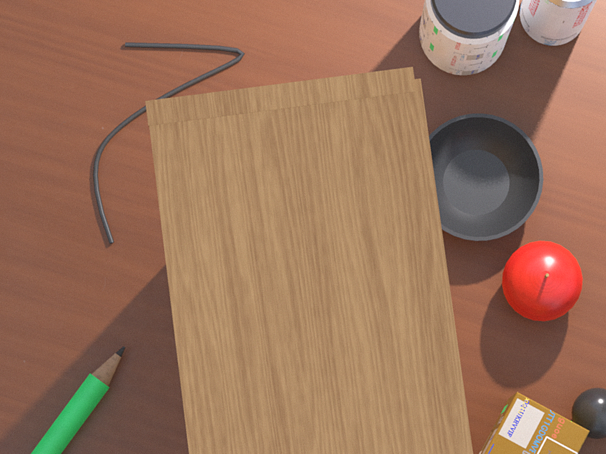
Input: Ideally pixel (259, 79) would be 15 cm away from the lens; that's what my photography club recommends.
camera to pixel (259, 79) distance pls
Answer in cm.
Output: approximately 178 cm
